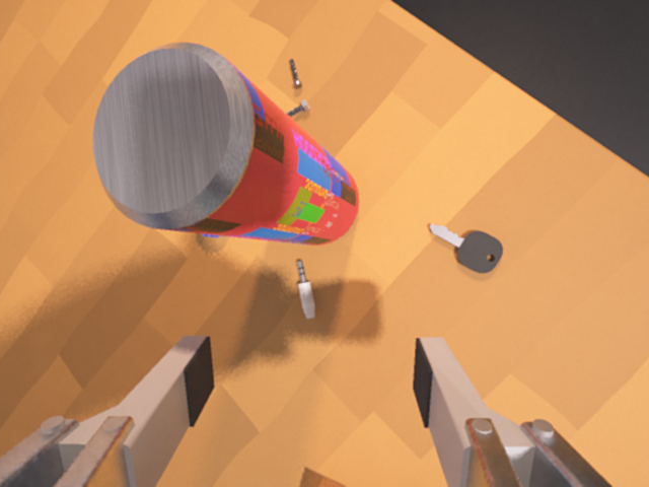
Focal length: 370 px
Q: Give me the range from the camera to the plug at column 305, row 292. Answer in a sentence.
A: It's about 22.1cm away.
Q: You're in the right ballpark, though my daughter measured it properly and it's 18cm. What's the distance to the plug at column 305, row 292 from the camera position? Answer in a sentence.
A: The answer is 18cm.
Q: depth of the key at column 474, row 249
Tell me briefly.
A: 15.9cm.
